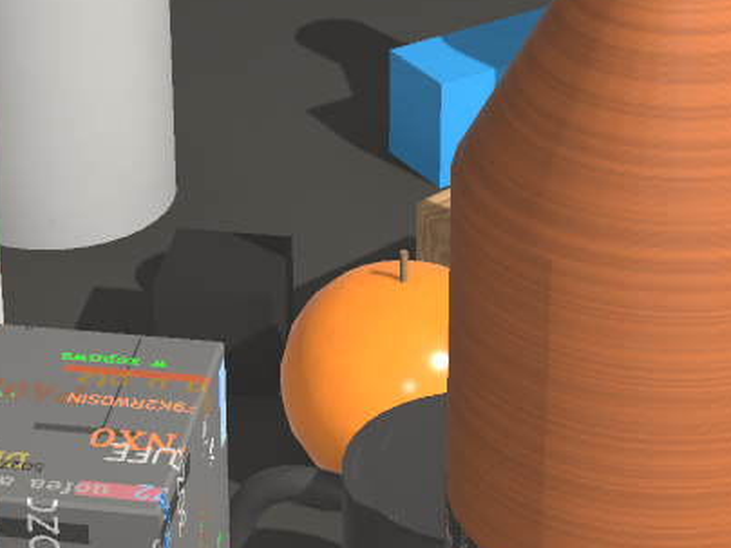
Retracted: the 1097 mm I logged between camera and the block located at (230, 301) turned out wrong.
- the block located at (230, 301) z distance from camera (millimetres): 922
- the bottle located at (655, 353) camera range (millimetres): 550
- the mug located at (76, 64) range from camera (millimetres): 990
